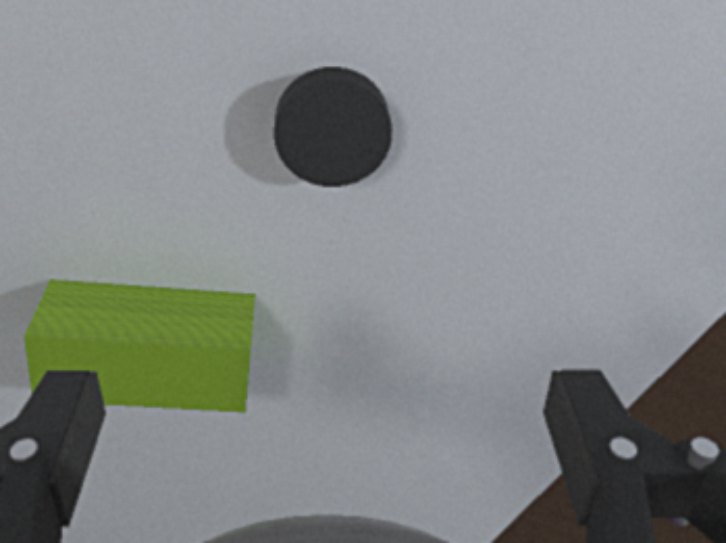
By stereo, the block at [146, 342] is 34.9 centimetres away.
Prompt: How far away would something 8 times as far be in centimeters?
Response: 279.2

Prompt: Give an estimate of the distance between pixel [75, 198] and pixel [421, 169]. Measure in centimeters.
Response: 16.3

